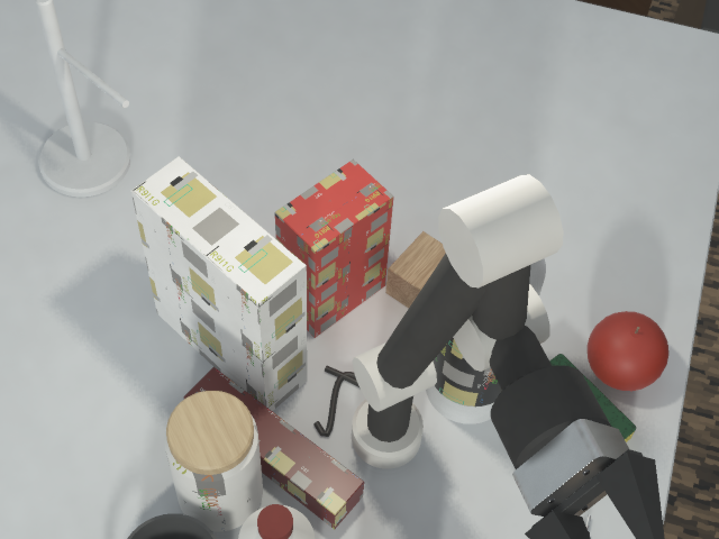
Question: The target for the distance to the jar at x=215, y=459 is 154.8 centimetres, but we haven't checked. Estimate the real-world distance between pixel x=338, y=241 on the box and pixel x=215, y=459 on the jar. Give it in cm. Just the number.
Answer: 24.9

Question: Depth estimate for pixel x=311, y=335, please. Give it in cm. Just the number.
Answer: 126.7

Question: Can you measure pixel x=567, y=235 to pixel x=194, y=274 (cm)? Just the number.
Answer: 46.3

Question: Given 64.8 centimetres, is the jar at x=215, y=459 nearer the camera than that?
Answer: no

